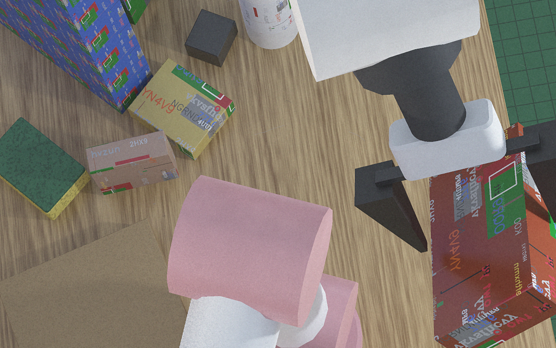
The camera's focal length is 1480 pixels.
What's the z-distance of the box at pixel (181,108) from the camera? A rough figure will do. About 160 centimeters
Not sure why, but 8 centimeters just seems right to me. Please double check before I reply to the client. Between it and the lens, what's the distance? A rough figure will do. About 160 centimeters
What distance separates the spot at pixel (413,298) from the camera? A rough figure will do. About 153 centimeters
